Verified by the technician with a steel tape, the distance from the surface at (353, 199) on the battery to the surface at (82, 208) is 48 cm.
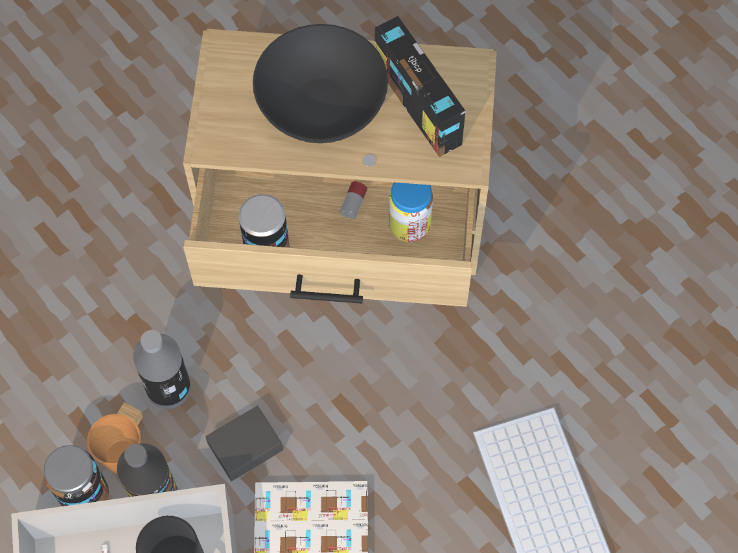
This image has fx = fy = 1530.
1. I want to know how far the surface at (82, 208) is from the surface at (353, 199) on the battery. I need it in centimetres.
48 centimetres
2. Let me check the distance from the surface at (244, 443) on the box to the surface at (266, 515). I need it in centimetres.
11 centimetres
